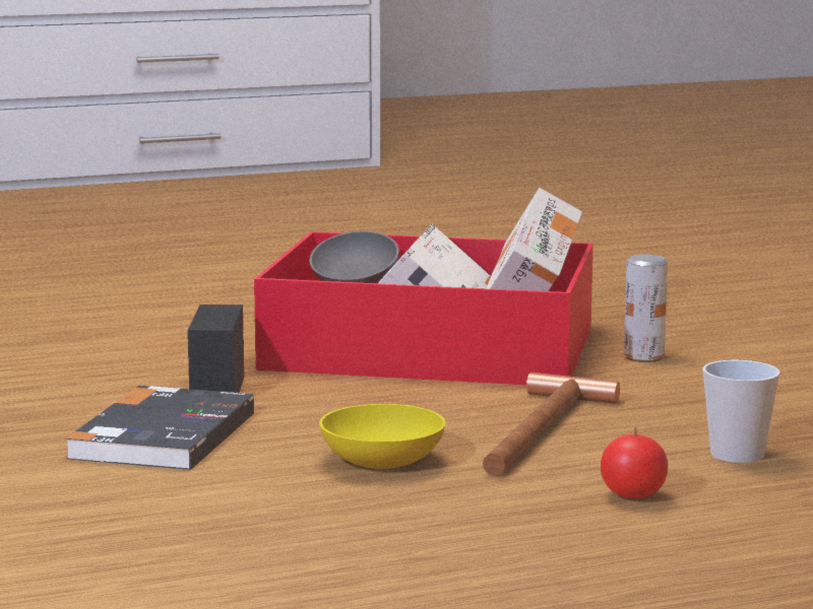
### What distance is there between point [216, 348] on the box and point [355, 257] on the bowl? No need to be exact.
A string stretched from point [216, 348] on the box to point [355, 257] on the bowl would measure 0.4m.

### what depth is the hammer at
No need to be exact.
The camera is separated from the hammer by 2.2m.

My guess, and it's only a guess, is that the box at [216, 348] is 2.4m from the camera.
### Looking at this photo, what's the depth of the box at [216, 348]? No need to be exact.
The box at [216, 348] is at a depth of 2.3m.

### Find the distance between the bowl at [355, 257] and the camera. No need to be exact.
The bowl at [355, 257] has a depth from the camera of 2.6m.

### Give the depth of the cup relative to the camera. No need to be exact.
The z-distance from the camera to the cup is 2m.

